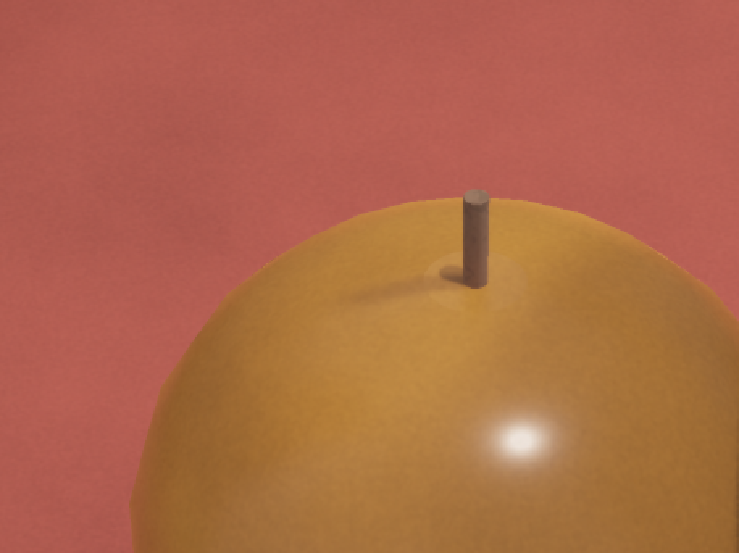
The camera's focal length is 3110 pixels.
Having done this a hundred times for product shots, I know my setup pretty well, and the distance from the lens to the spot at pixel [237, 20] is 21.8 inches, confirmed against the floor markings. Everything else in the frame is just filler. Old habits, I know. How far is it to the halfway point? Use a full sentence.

It works out to 10.9 inches.

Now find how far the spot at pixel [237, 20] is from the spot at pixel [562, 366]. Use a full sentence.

The distance from the spot at pixel [562, 366] to the spot at pixel [237, 20] is 8.5 inches.

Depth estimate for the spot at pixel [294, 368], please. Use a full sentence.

The camera sees the spot at pixel [294, 368] at a depth of 14 inches.

